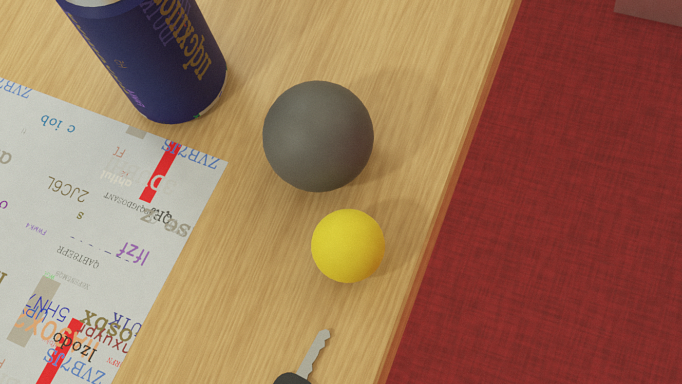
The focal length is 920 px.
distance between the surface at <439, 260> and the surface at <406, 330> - 12.8 centimetres
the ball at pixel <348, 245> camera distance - 50.9 centimetres
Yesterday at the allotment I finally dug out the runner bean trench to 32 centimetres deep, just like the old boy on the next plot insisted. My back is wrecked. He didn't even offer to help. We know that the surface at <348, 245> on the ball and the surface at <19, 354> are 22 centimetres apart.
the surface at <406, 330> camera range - 149.4 centimetres
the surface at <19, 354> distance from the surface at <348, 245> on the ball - 22 centimetres
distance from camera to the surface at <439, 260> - 153.2 centimetres
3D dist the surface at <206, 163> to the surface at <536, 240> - 101.4 centimetres
